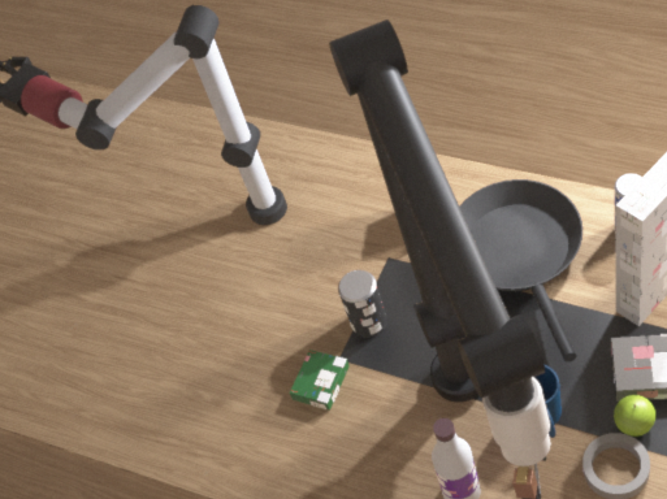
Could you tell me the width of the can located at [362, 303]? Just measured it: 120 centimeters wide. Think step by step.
120 centimeters can't be right, so I'll go by the picture.
Depth ≈ 192.9 cm
Opposite edges: (345, 309), (380, 297)
Size in pixels = √((380 - 345)² + (309 - 297)²) = 37 px
Focal length ≈ 1140 px
True size = depth × size in pixels / focal length = 192.9 × 37 / 1140 = 6.3 cm
